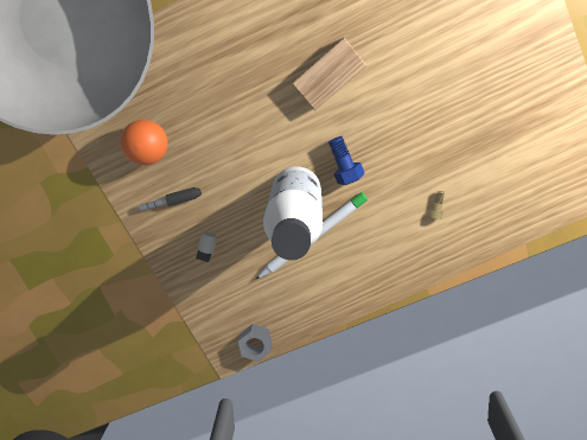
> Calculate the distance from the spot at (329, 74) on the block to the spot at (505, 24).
Roughly 17.2 cm.
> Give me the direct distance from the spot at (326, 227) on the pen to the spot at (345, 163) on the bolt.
About 7.1 cm apart.
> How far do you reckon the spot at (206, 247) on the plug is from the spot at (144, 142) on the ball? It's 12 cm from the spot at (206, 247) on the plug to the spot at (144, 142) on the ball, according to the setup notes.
From what you told me, 12 cm.
